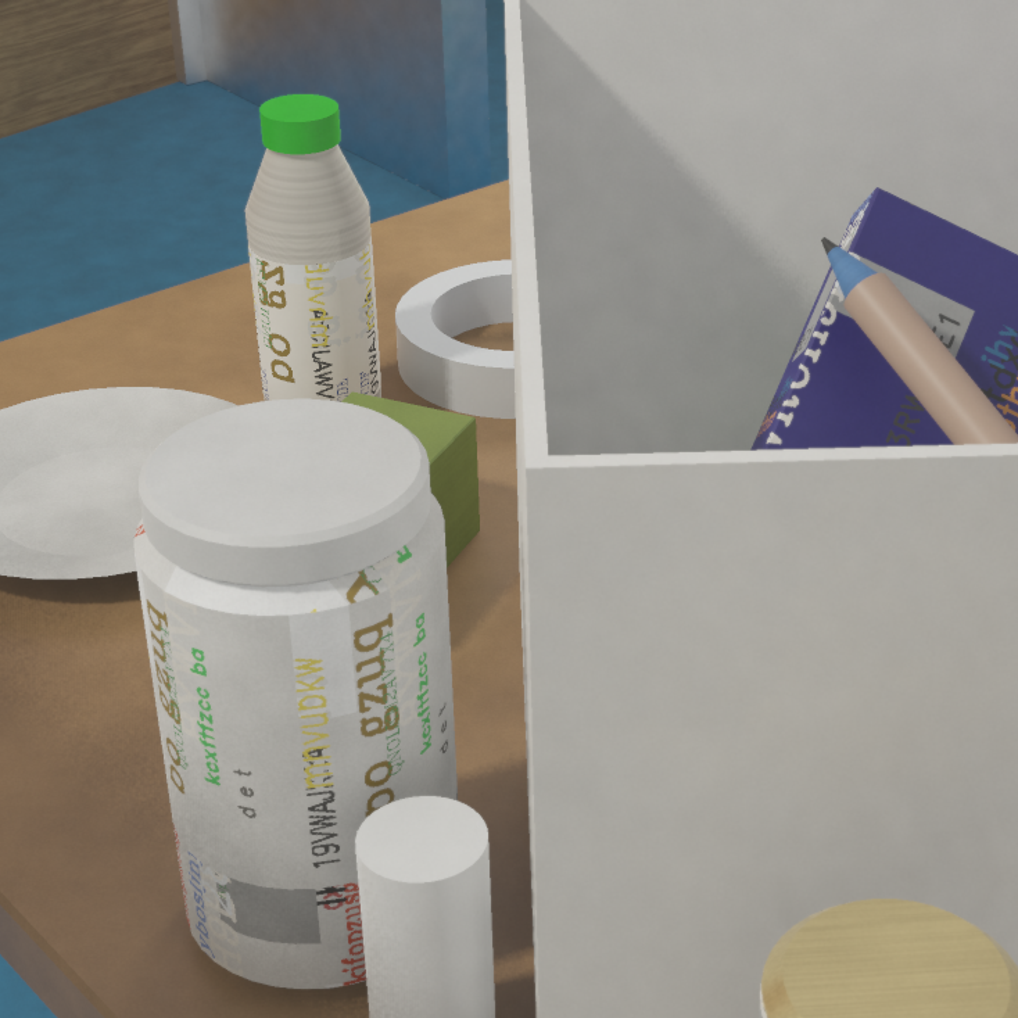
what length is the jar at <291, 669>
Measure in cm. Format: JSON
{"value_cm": 16.4}
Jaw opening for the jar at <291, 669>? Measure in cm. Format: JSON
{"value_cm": 7.8}
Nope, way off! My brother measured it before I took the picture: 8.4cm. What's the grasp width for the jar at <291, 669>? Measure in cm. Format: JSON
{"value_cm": 8.4}
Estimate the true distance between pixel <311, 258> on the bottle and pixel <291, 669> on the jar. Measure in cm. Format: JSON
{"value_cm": 34.6}
